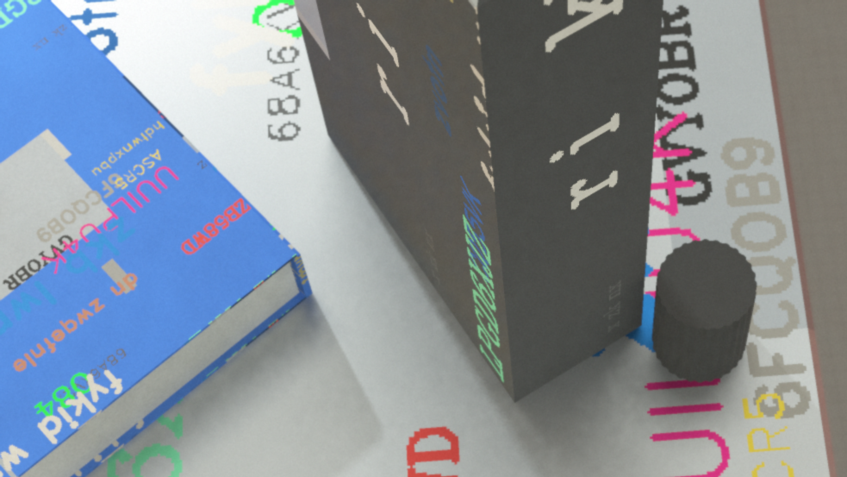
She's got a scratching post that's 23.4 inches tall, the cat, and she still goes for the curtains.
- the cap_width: 0.9 inches
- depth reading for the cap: 16 inches
